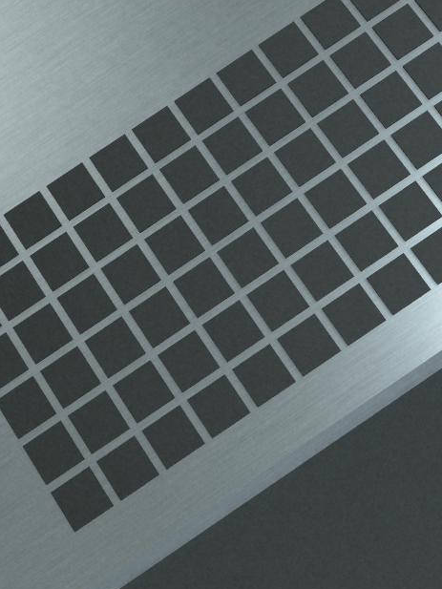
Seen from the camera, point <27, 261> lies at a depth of 37 centimetres.
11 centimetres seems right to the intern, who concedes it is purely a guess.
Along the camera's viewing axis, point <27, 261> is 37 centimetres out.
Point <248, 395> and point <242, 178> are 8 centimetres apart.
